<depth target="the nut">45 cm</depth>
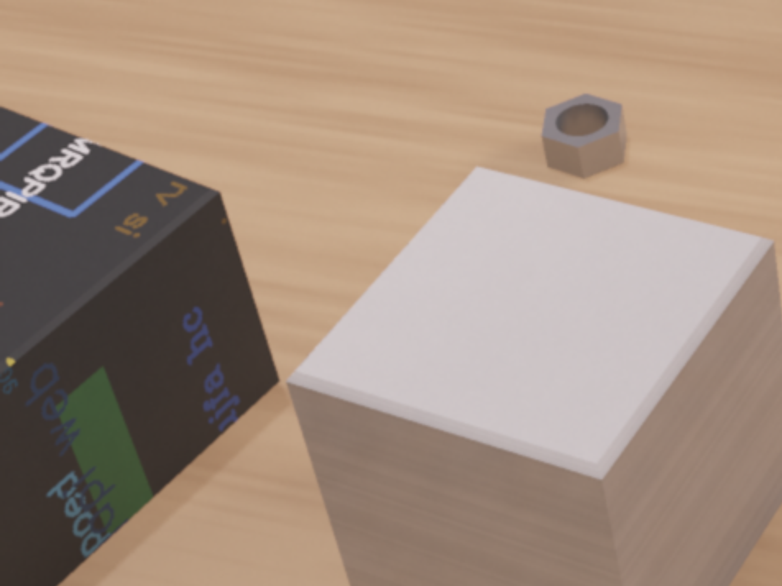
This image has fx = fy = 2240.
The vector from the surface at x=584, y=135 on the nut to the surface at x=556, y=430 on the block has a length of 15 cm.
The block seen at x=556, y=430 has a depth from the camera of 31 cm.
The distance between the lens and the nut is 45 cm.
